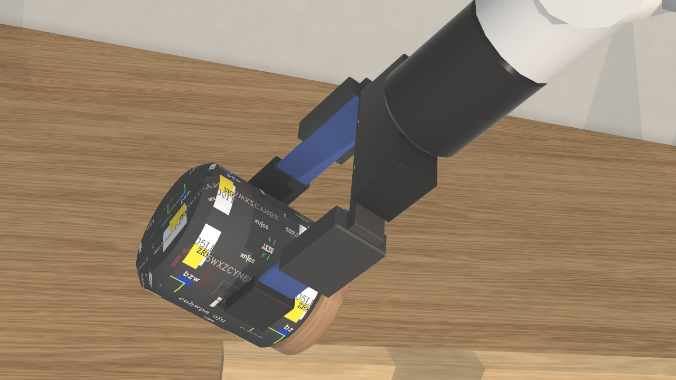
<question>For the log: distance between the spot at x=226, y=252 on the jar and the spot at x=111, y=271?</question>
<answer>approximately 211 centimeters</answer>
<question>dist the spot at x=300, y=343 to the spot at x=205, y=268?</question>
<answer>approximately 7.8 centimeters</answer>
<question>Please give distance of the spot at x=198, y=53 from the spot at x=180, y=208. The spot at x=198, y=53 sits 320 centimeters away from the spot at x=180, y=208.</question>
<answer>320 centimeters</answer>
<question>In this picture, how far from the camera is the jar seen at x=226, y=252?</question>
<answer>approximately 54 centimeters</answer>
